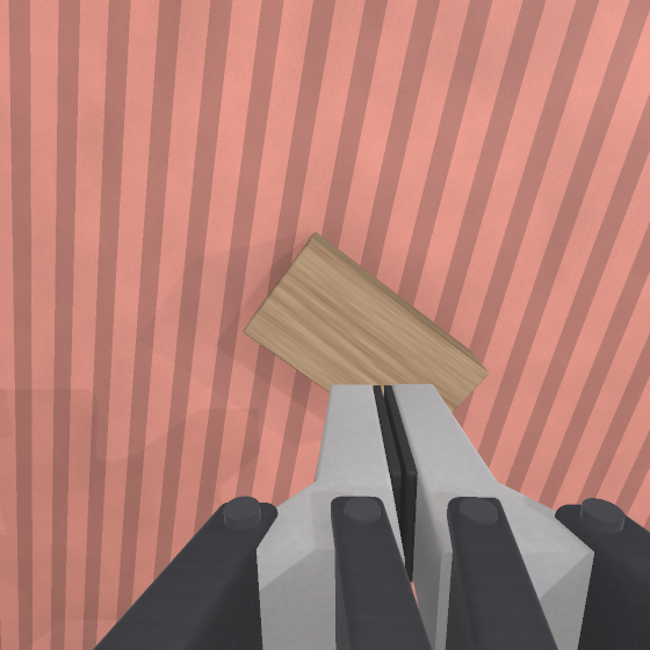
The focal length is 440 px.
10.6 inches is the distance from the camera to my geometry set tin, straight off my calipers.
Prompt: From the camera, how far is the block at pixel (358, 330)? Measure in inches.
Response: 6.1 inches

